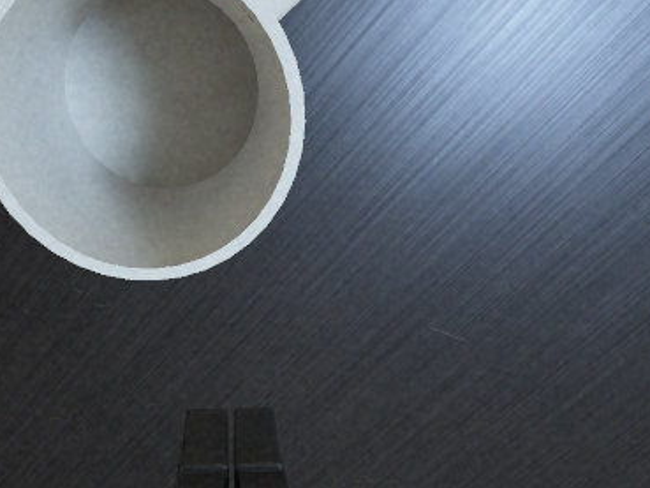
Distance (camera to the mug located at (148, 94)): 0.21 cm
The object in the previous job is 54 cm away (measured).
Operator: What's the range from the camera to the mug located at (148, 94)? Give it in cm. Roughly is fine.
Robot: I think there's been a mix-up: it looks like 19 cm, not 0.21 cm.
